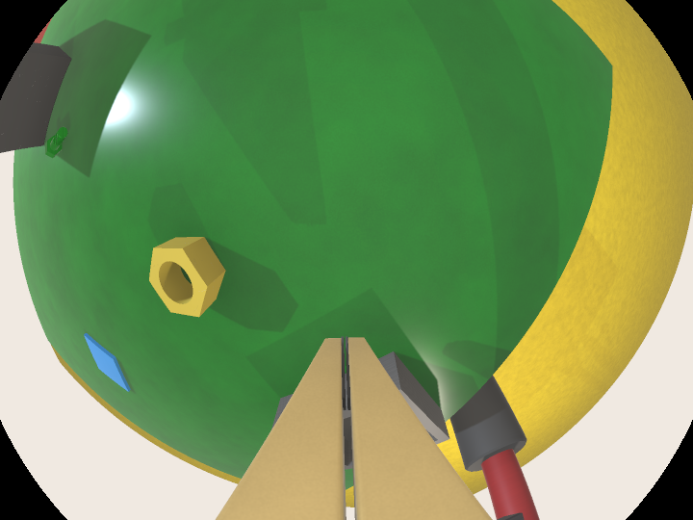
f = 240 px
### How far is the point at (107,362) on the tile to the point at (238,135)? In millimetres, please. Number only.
316

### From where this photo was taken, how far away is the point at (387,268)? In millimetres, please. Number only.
117

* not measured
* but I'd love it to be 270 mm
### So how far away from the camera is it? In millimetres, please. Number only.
117

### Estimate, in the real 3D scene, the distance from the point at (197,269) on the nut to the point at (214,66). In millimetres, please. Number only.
106

